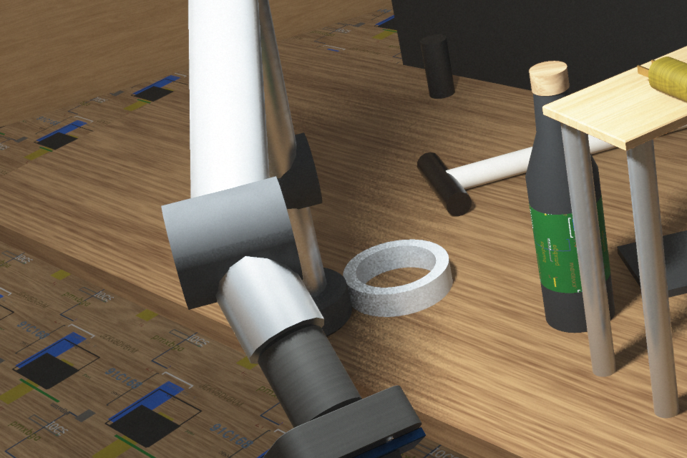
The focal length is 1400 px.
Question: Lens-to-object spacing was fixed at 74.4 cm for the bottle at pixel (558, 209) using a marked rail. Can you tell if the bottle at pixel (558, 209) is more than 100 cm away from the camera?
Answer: nope

